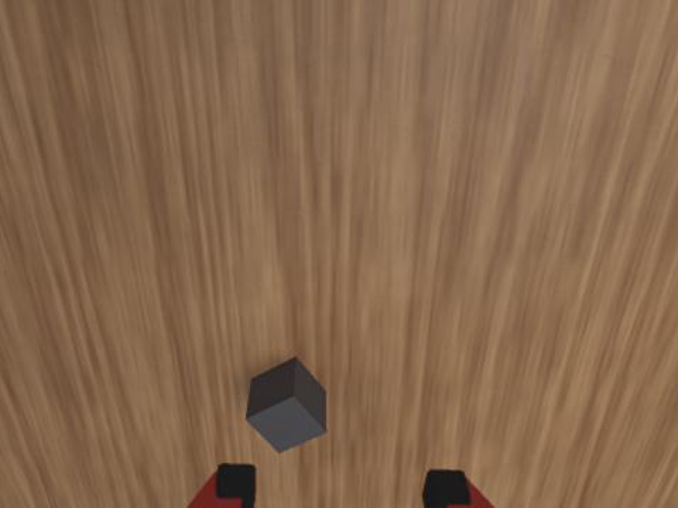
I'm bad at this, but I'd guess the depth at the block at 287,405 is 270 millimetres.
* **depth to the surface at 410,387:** 280 millimetres
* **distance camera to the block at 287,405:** 250 millimetres
